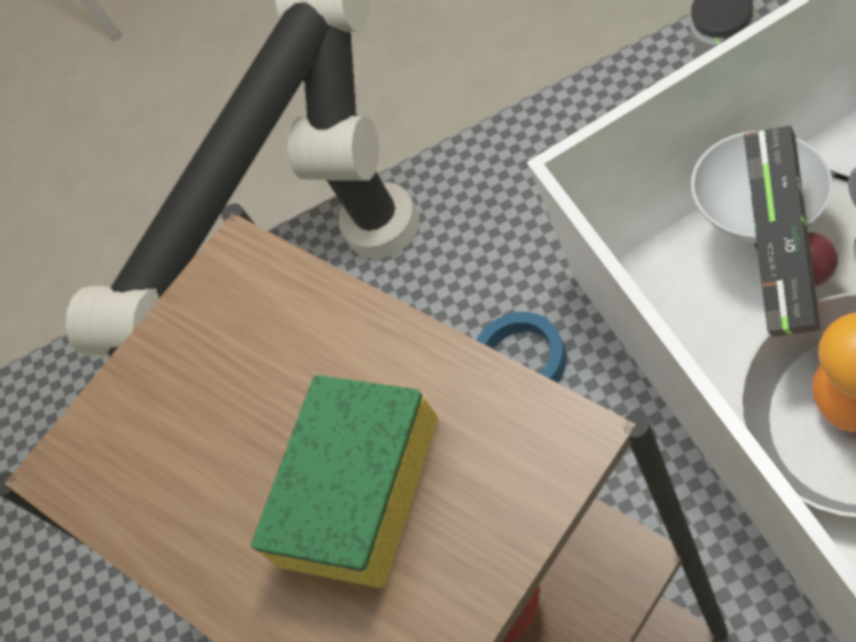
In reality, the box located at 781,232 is 4.8cm wide.
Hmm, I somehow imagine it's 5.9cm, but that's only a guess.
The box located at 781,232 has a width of 4.8cm.
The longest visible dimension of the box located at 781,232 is 20cm.
